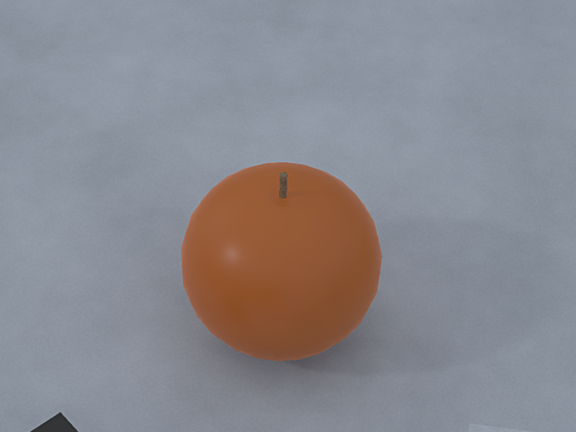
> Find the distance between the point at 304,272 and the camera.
The point at 304,272 sits 16.8 inches from the camera.
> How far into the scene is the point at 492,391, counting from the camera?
Relative to the camera, the point at 492,391 sits at a depth of 18.3 inches.
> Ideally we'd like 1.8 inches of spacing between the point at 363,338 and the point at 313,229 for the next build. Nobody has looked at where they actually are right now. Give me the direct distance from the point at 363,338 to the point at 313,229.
The direct distance between the point at 363,338 and the point at 313,229 works out to 2.6 inches.
